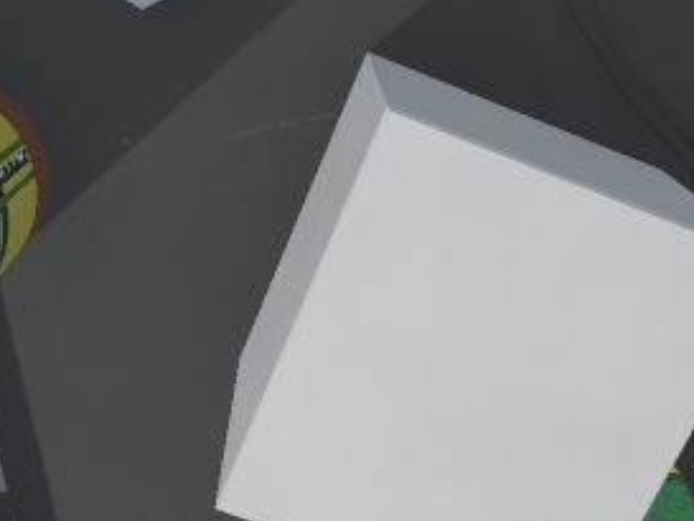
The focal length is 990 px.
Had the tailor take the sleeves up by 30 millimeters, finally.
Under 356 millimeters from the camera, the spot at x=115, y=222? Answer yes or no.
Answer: yes
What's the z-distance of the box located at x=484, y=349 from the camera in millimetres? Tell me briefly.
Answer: The camera is 225 millimeters from the box located at x=484, y=349.
